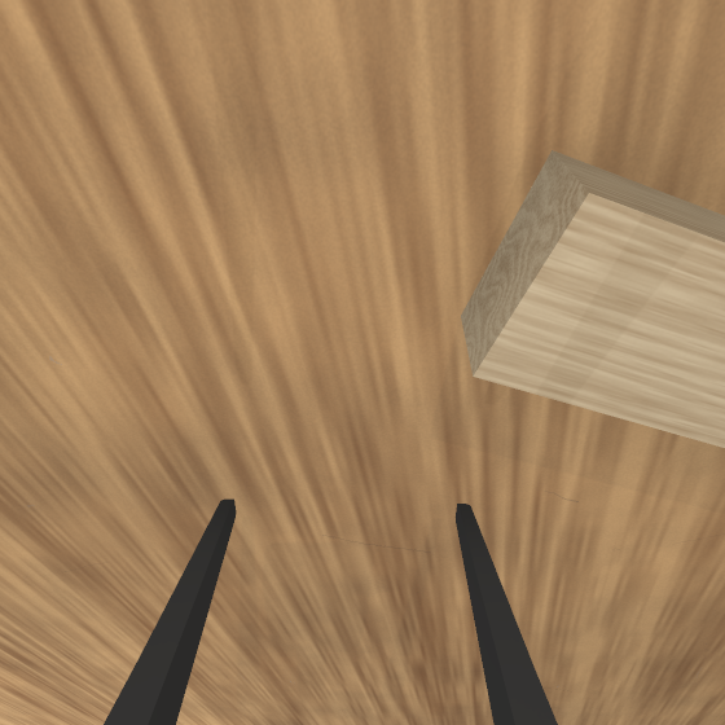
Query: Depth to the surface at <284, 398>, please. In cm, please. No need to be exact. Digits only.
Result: 15
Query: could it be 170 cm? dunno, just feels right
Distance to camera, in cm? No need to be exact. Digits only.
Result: 15
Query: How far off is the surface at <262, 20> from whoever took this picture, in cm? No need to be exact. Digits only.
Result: 9
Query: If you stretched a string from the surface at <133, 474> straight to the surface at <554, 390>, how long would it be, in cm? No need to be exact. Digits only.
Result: 15
